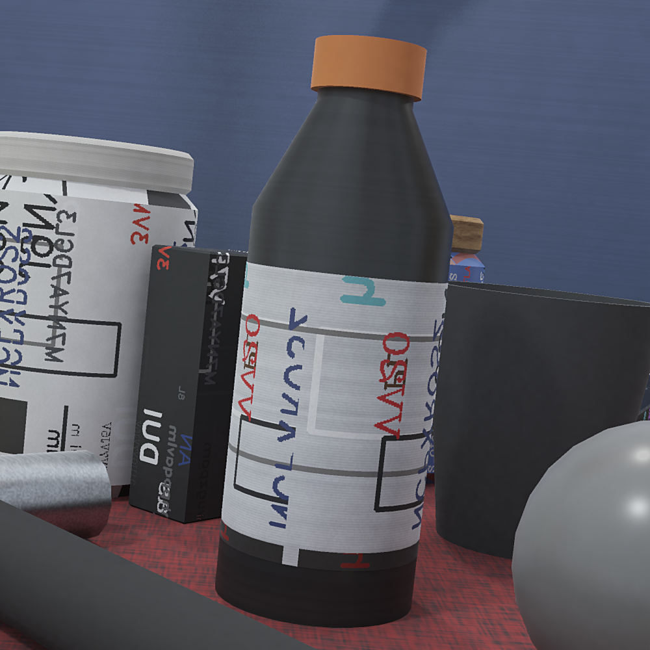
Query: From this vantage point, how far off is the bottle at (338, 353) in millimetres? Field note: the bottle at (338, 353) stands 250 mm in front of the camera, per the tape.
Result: 250 mm
